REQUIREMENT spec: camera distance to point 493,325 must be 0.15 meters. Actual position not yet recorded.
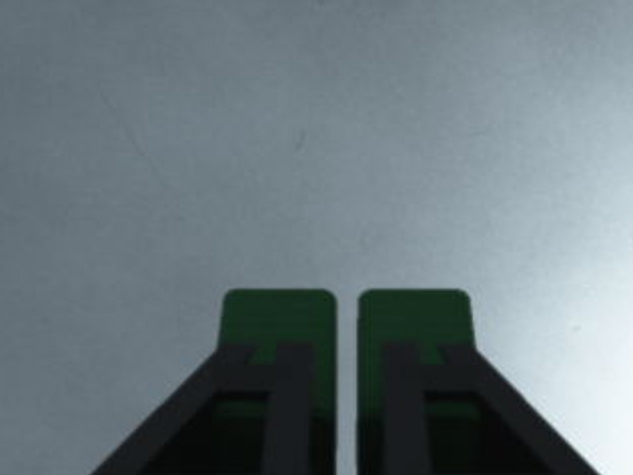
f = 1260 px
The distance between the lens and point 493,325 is 0.205 meters.
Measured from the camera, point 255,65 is 0.179 meters away.
